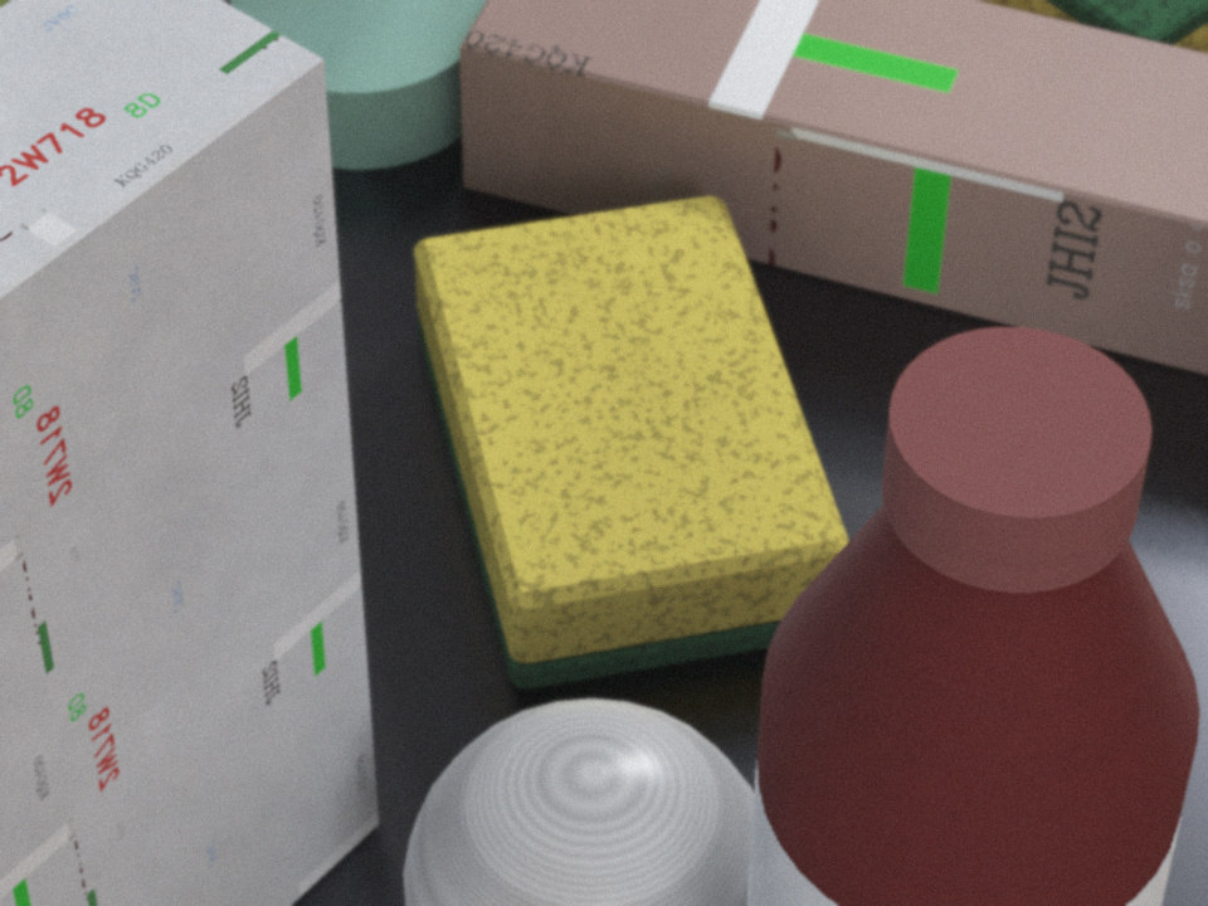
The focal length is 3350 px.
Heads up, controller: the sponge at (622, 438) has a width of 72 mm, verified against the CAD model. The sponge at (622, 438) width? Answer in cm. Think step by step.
True size ≈ 7.2 cm (from the question)
Answer: 7.2 cm
